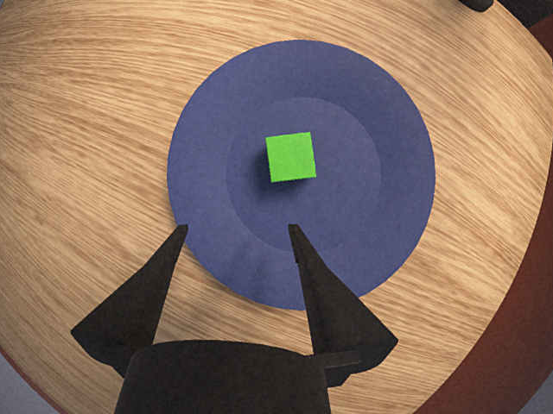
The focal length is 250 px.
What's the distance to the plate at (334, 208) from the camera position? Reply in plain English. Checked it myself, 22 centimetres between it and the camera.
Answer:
The depth at the plate at (334, 208) is 22 centimetres.
